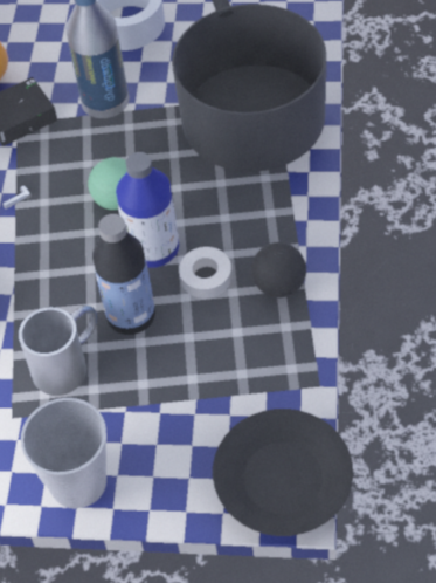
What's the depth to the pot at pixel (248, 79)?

6.1 feet

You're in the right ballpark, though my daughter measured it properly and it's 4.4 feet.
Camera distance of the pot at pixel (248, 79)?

4.4 feet

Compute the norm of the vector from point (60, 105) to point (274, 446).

1.4 feet

